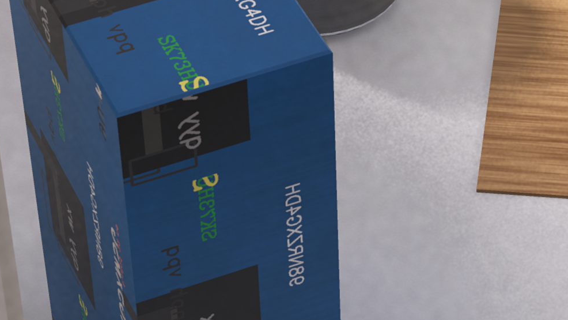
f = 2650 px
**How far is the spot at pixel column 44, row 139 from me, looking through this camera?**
30.6 inches

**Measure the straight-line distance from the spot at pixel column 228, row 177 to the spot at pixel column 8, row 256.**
8 inches

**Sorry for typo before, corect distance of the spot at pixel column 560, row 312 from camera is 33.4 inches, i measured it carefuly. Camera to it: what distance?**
33.4 inches

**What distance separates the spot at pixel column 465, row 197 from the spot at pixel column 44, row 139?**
6.9 inches

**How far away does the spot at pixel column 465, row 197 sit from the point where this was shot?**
35 inches

